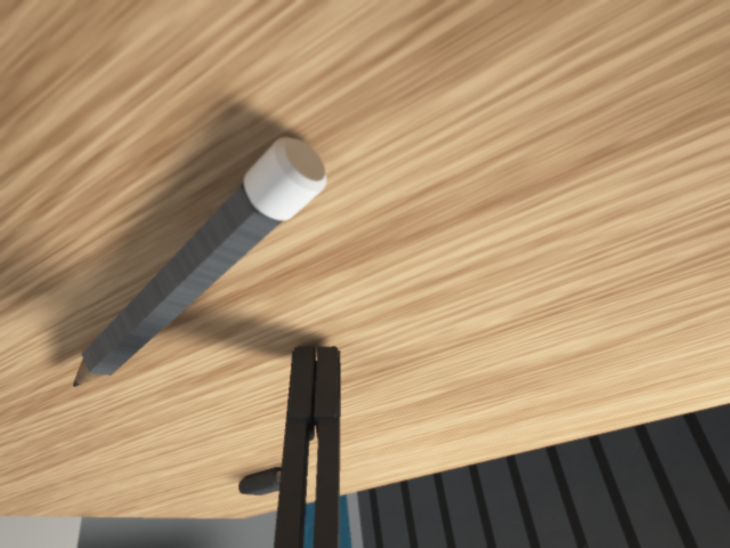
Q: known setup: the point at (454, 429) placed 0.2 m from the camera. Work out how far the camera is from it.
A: 0.2 m.
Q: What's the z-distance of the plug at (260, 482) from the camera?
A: About 0.212 m.
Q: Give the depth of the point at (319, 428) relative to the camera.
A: About 0.094 m.
